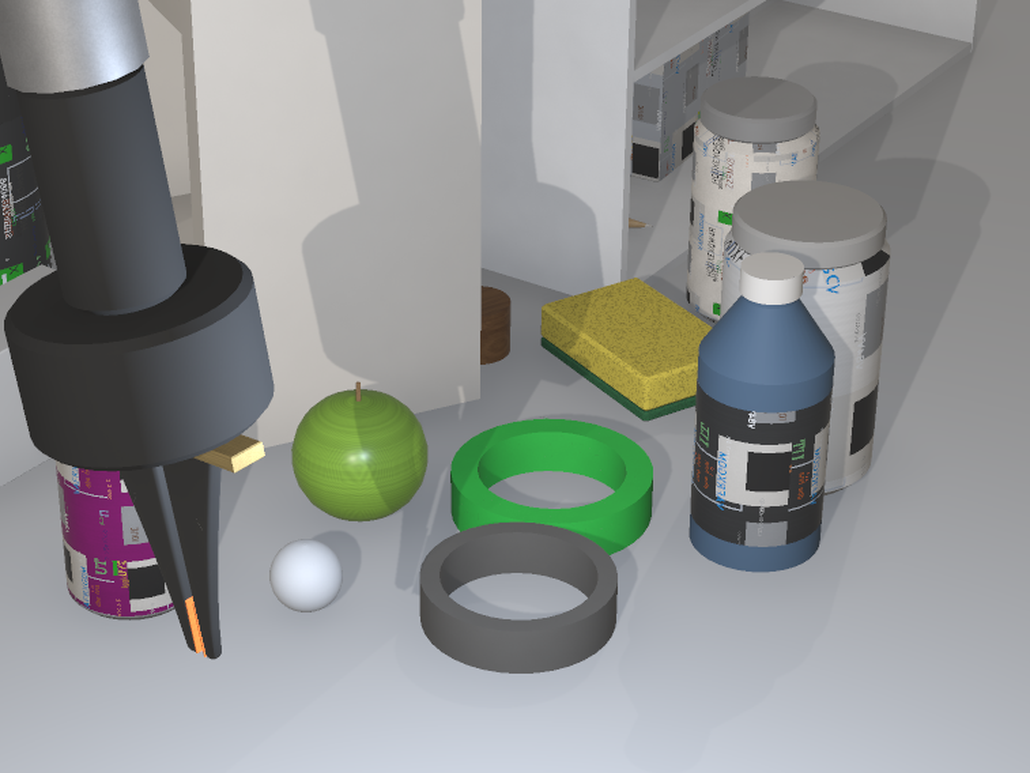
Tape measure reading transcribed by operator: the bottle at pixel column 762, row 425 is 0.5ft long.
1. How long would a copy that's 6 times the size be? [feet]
3ft.
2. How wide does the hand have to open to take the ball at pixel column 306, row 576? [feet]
0.1ft.
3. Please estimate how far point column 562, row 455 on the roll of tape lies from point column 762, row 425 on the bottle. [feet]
0.5ft.
